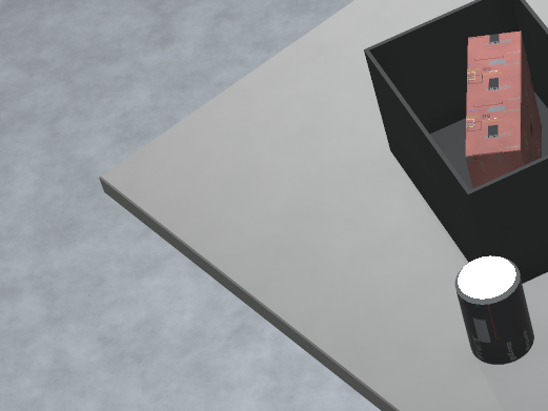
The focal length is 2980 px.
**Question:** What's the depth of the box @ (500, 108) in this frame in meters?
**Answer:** 3.45 m from the camera.

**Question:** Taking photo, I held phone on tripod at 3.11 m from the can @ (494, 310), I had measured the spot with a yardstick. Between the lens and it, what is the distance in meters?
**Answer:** It's 3.11 m away.

